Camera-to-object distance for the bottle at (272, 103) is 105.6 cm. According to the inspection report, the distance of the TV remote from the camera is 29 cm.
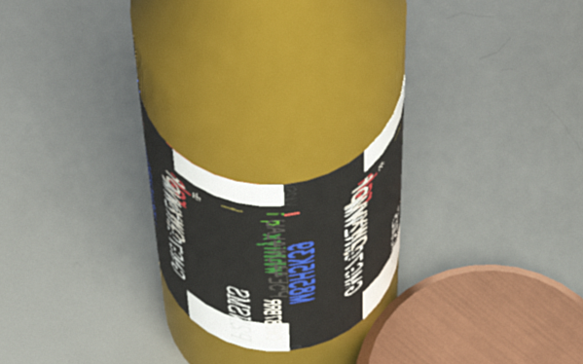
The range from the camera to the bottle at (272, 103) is 105.6 cm.
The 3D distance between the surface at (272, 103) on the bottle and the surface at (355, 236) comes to 11.7 cm.
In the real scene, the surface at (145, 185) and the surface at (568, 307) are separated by 19.1 cm, point to point.
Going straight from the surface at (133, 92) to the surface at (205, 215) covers 20.7 cm.
